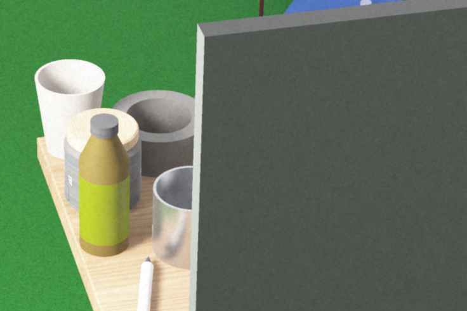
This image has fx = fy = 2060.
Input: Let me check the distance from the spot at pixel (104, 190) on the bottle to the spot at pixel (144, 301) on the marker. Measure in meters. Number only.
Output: 0.13
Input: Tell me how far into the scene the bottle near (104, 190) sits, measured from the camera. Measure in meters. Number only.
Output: 2.16
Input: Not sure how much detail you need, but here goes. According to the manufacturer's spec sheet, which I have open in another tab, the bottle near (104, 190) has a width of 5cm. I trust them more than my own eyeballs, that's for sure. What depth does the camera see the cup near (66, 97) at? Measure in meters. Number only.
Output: 2.18
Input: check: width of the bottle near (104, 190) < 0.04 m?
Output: No.
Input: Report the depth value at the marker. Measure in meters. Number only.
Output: 2.01
